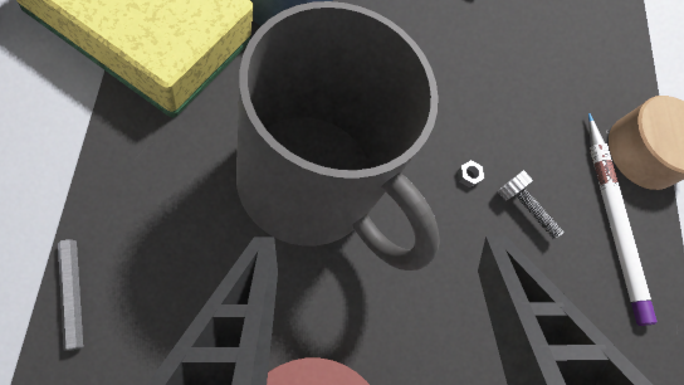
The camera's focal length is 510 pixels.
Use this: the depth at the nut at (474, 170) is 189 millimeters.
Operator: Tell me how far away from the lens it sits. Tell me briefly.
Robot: 189 millimeters, going by the figure you gave.
